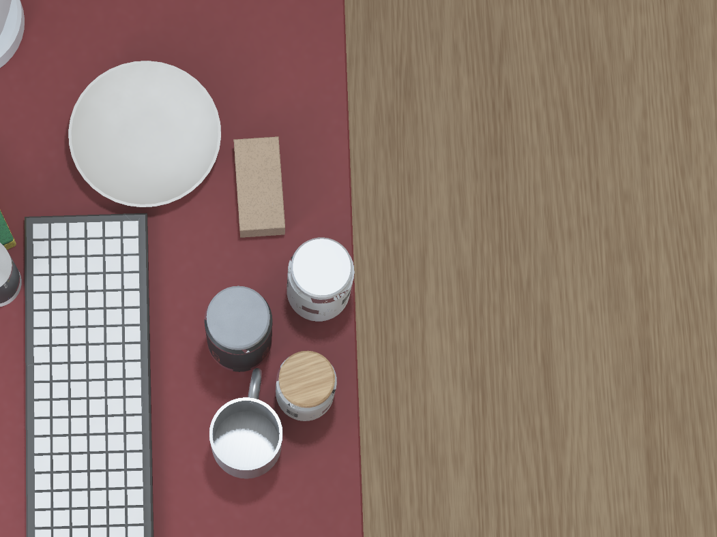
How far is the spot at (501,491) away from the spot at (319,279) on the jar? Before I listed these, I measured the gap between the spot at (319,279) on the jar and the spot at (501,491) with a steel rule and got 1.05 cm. Roughly 1.05 meters. The 1.05 cm figure must have the wrong number or unit.
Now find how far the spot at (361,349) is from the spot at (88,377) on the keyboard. About 0.97 meters apart.
